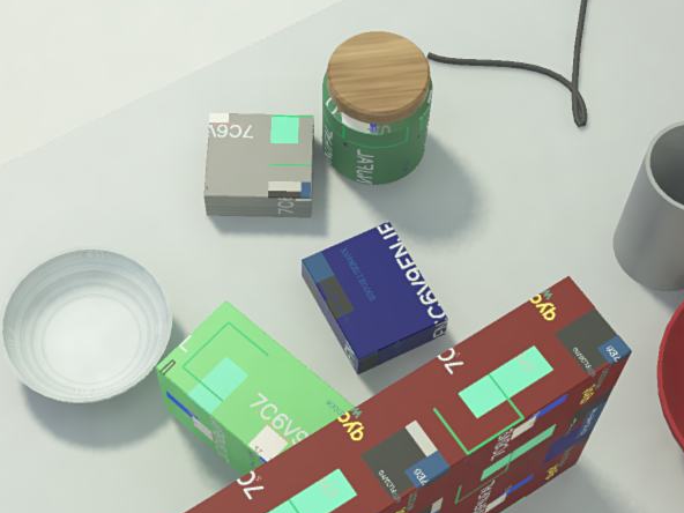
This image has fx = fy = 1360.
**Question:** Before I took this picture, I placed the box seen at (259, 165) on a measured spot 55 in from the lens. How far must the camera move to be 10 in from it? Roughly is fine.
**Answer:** 45 in.

